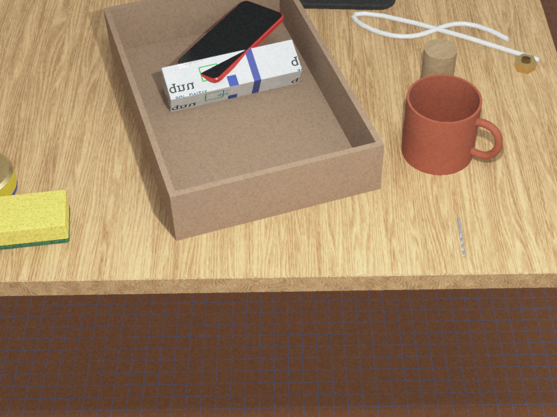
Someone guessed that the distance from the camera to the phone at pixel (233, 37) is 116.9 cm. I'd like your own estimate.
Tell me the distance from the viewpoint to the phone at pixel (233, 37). About 133 cm.
